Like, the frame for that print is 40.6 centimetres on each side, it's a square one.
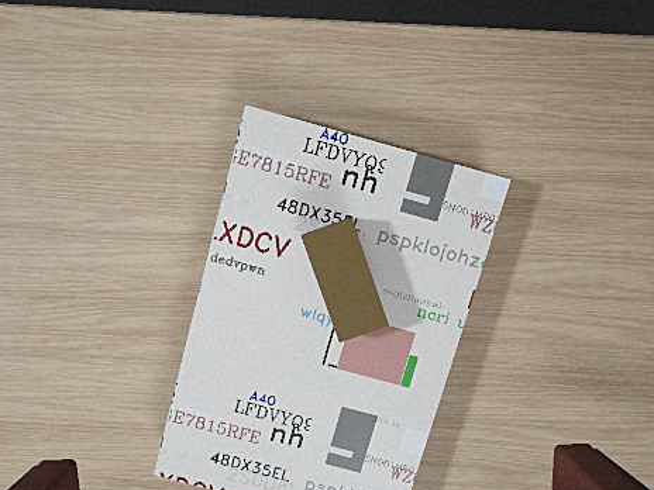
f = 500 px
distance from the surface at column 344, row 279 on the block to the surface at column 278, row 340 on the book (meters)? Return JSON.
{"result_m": 0.058}

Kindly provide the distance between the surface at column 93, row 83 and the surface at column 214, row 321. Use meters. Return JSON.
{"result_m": 0.161}

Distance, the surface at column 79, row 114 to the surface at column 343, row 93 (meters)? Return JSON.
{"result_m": 0.16}

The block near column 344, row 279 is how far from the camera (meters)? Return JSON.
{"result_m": 0.259}

